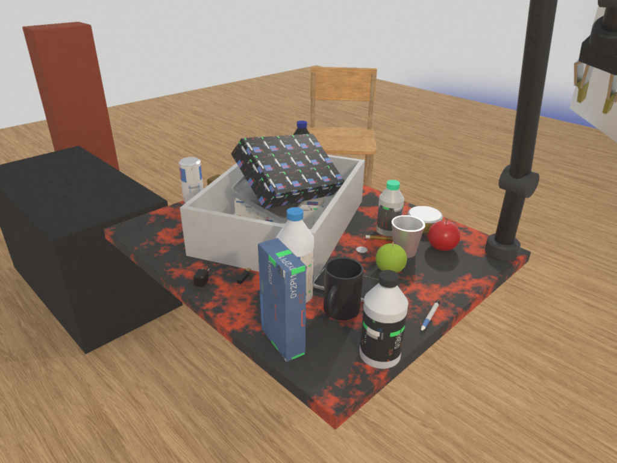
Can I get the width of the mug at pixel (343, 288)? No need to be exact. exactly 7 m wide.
Roughly 7 cm. The 7 m figure must have the wrong number or unit.

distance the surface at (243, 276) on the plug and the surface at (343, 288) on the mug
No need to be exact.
24 cm.

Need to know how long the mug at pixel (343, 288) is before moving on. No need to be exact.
12 cm.

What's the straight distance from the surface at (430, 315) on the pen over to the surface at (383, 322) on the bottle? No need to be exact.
19 cm.

